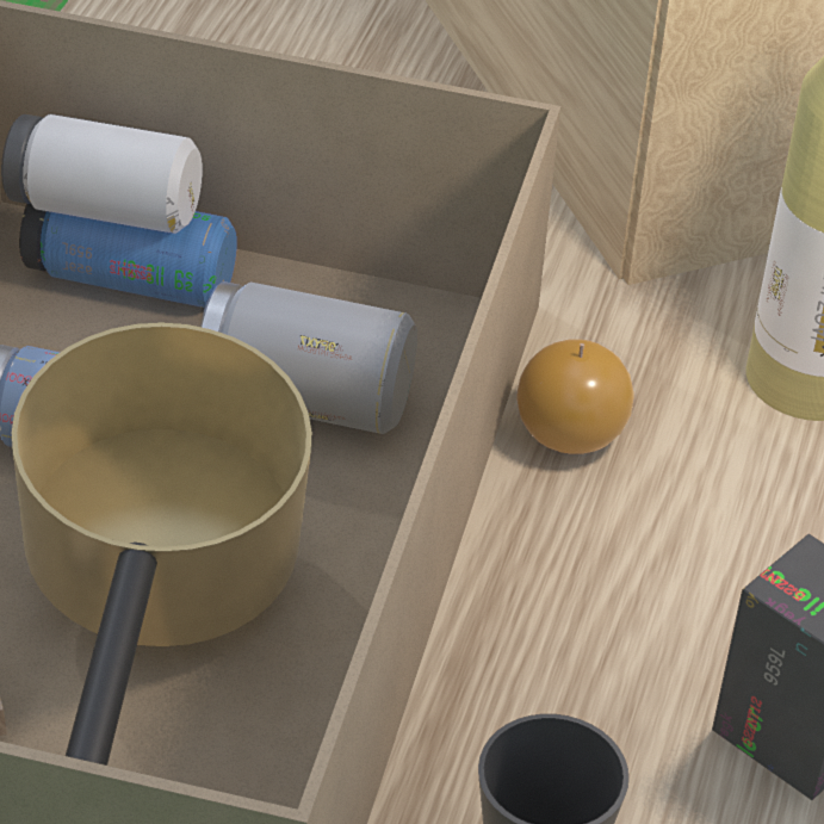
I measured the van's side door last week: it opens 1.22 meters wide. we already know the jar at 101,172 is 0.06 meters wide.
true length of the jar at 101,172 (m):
0.13
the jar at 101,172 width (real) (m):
0.06
